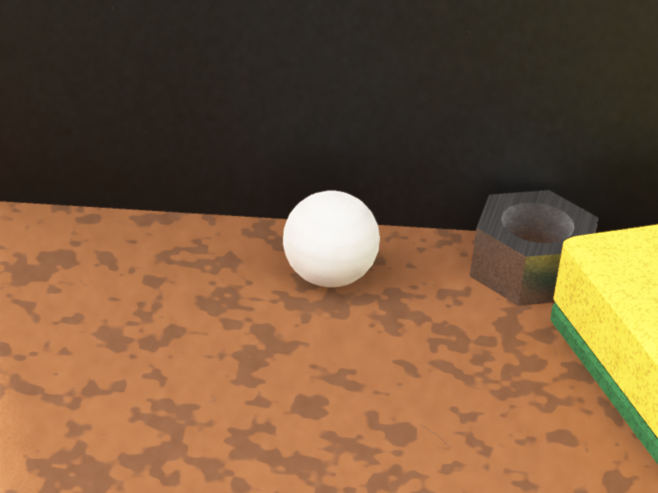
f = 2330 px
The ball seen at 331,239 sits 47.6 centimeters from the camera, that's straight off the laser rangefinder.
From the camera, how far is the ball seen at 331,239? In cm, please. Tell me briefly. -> No need to estimate: it's 47.6 cm.
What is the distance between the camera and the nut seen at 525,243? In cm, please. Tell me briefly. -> 48.7 cm.
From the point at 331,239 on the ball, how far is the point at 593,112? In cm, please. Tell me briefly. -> Straight line: 6.5 cm.
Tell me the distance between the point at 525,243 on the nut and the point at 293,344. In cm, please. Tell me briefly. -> It comes to 5.5 cm.
